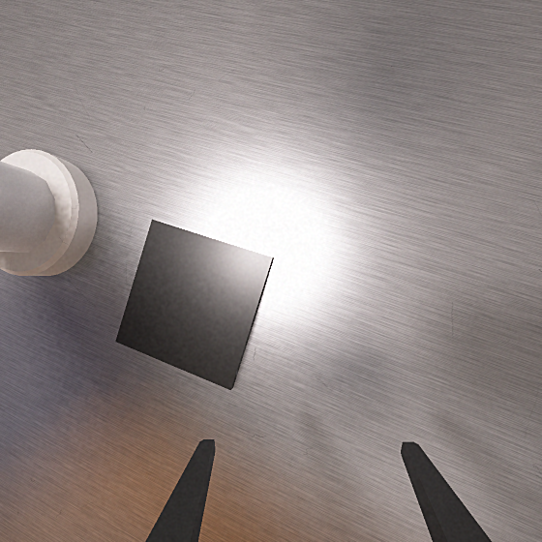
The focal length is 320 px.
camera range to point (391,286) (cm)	19
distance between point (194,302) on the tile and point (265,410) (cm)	8
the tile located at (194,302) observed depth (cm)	21
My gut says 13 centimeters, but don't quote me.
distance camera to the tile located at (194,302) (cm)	21
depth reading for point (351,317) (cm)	19
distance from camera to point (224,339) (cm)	20
